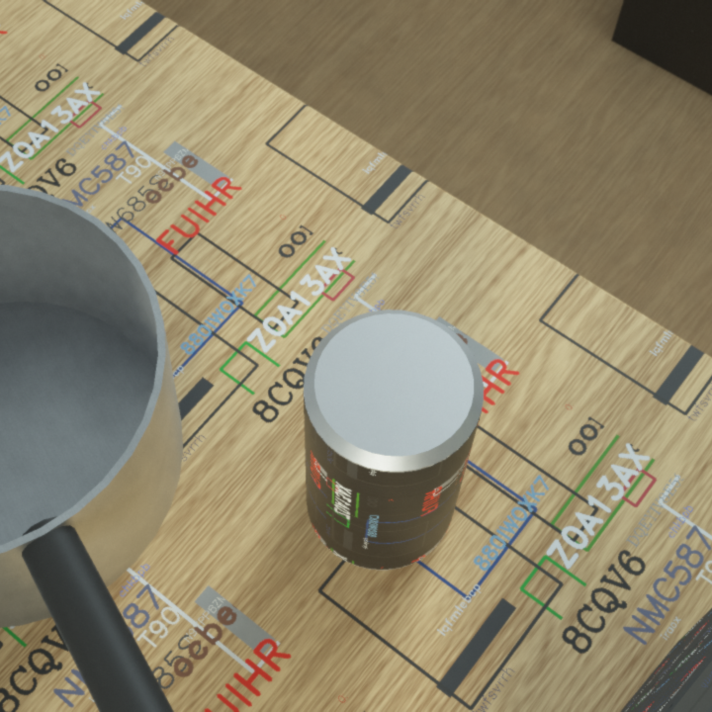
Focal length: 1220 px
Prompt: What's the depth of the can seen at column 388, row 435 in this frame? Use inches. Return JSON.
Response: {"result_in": 17.1}

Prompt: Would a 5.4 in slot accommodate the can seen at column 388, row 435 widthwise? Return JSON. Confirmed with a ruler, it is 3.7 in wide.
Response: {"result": true}

